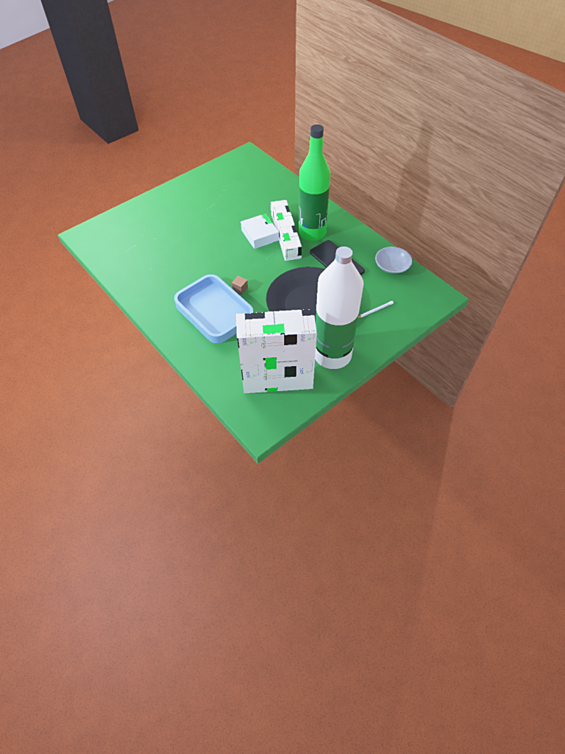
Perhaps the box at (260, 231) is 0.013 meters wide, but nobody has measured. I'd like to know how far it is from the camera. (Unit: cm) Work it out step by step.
Physical span: about 8.1 cm
Edge pixels: (245, 236), (274, 226)
Apparent span = sqrt((274 - 245)^2 + (236 - 226)^2) = 31 px
Focal length: about 540 px
Depth = focal length * physical span / apparent span = 540 * 8.1 / 31 = 141.1 cm
